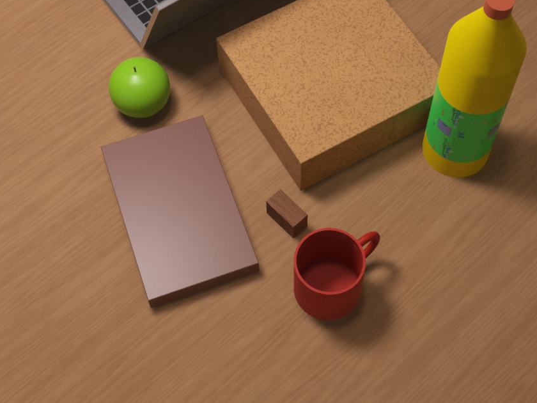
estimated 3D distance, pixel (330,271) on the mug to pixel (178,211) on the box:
20 centimeters.
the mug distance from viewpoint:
116 centimeters.
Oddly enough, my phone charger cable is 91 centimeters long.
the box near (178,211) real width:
14 centimeters.
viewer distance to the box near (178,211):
117 centimeters.
